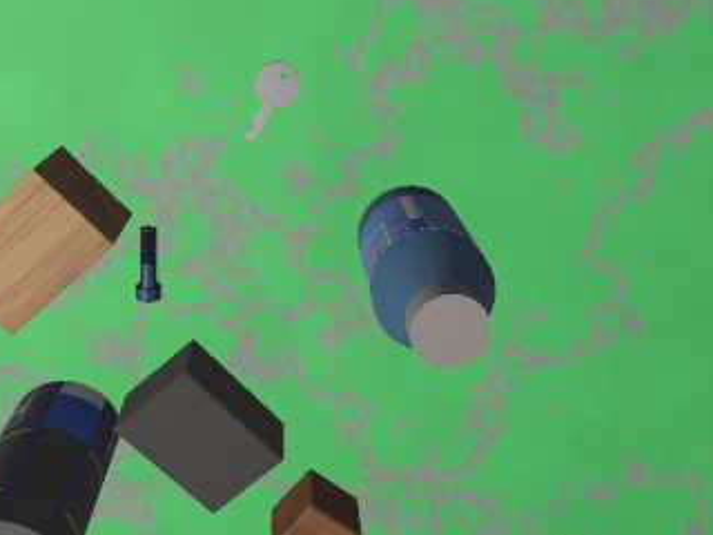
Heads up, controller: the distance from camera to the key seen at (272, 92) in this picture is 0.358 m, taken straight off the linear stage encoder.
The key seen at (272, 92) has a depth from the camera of 0.358 m.
